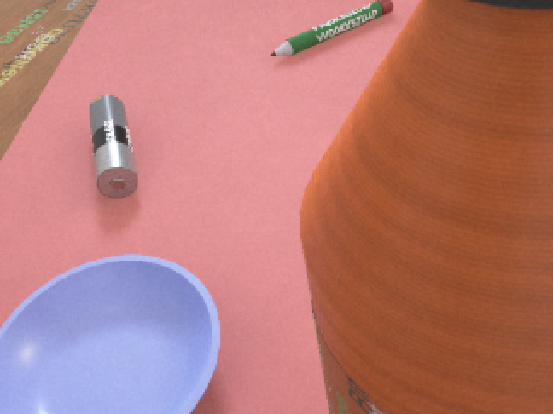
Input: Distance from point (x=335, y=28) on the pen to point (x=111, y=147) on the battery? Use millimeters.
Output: 167mm
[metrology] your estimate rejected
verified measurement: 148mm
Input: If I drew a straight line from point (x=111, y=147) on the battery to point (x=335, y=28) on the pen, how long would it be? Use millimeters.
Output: 148mm
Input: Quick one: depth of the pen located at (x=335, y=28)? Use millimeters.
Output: 337mm
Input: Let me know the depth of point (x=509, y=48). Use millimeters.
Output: 57mm
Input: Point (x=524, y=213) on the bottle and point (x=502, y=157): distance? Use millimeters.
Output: 6mm
